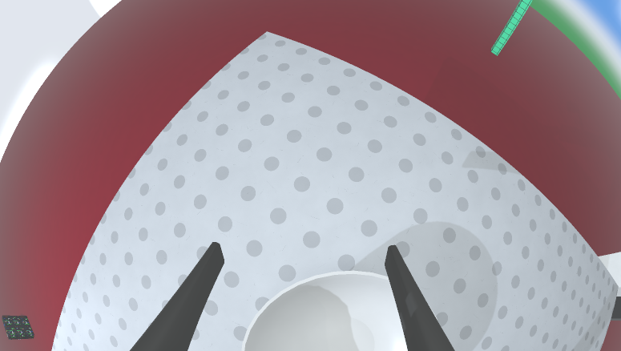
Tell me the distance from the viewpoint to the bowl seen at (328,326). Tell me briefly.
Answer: Roughly 0.228 metres from the viewpoint.
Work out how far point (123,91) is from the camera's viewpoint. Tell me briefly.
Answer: About 1.218 metres from the camera.
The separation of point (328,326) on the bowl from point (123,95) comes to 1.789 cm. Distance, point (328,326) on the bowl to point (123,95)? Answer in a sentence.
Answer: That 1.789 cm doesn't fit this picture. I'd estimate 1.789 metres.
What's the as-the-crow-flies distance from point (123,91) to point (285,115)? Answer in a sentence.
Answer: I get 1.64 metres.
